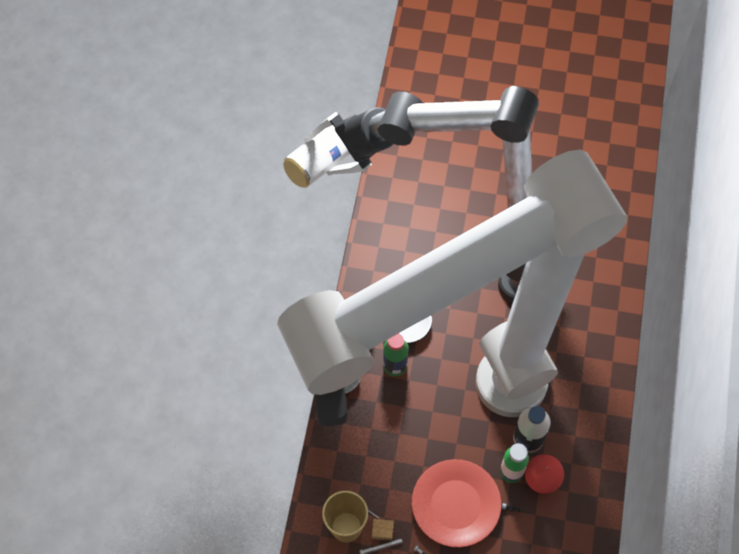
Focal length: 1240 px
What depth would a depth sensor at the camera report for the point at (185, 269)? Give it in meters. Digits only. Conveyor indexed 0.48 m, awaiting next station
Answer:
3.43
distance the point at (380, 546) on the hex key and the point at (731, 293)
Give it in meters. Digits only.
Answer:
0.76
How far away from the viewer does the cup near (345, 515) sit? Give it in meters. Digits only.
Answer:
2.26
